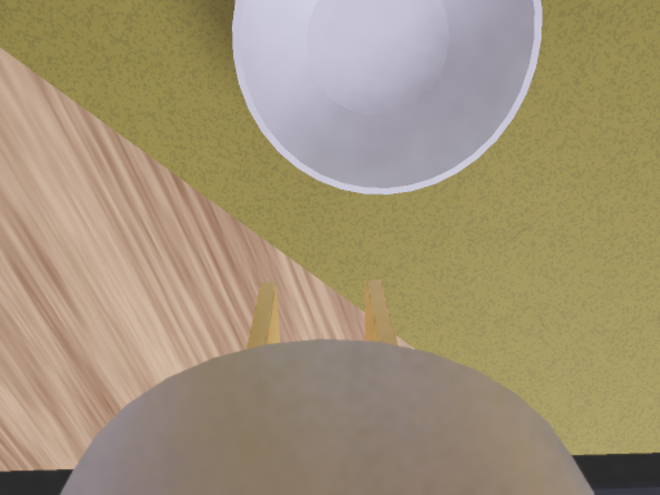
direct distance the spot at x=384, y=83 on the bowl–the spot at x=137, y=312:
19.2 cm
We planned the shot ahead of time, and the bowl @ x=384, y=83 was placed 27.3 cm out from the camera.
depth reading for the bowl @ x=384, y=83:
27.3 cm
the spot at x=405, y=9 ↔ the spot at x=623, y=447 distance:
34.9 cm
